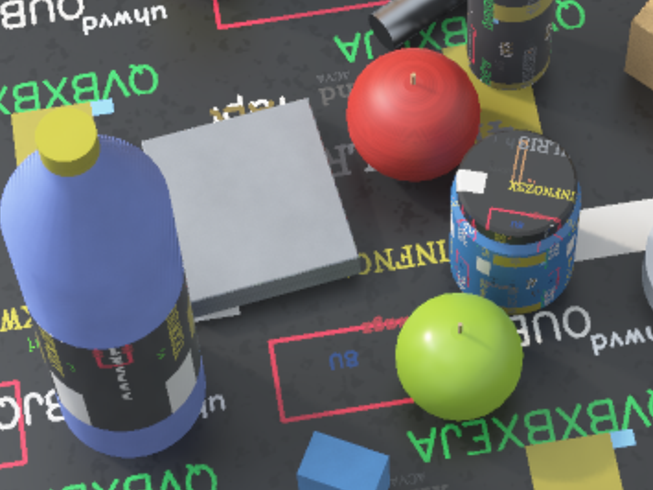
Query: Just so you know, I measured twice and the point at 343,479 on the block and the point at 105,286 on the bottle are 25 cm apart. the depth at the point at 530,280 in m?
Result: The depth is 1.66 m.
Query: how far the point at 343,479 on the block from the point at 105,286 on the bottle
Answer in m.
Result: 0.25 m, as you mentioned.
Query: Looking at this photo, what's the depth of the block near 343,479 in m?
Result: It's 1.6 m away.
